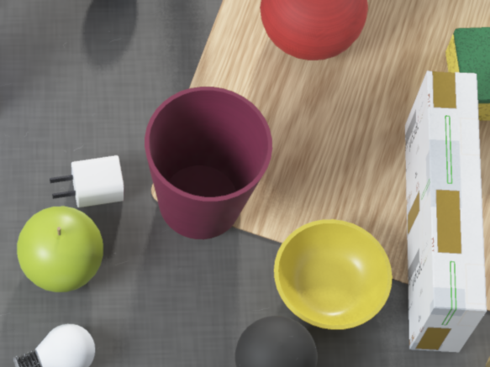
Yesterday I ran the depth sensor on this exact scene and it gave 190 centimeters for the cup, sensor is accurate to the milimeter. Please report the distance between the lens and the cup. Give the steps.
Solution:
Distance ≈ 190.0 cm (your figure)
There's nothing to calculate: the depth is 190.0 cm.
